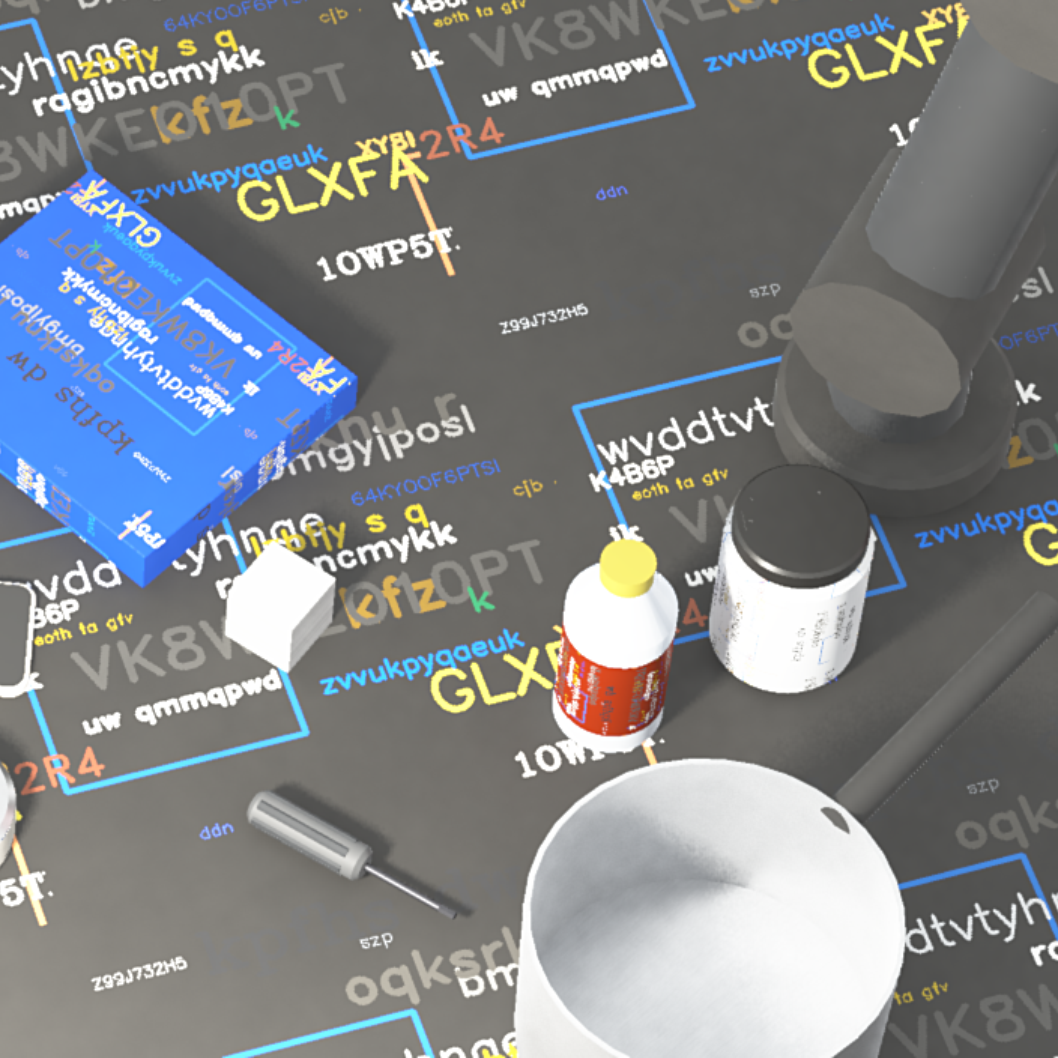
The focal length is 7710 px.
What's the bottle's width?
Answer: around 0.06m
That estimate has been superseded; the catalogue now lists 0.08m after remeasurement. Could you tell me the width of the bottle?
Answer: 0.08m
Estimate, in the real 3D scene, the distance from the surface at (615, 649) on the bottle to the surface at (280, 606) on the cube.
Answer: around 0.26m
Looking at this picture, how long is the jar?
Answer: around 0.17m
